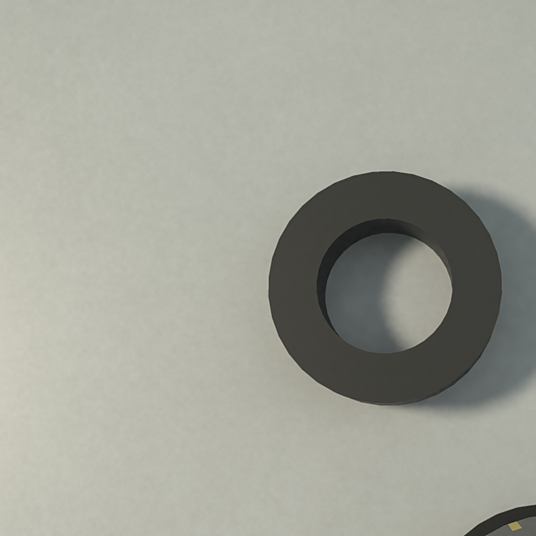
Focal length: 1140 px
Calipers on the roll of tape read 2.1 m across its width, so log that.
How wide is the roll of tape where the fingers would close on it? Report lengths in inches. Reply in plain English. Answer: I think there's been a mix-up: it looks like 2.1 in, not 2.1 m.
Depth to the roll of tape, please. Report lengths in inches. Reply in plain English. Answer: Looks like 10.6 in.
